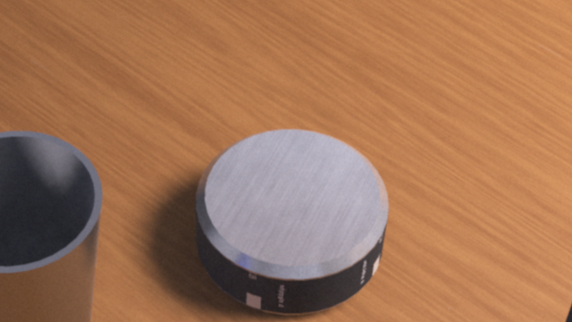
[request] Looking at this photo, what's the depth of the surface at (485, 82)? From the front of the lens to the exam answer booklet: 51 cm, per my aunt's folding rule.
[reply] 72.5 cm
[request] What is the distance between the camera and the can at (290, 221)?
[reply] 61.8 cm
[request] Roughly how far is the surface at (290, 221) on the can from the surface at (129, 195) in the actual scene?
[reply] 9.2 cm
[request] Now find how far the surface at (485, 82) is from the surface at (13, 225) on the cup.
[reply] 25.6 cm
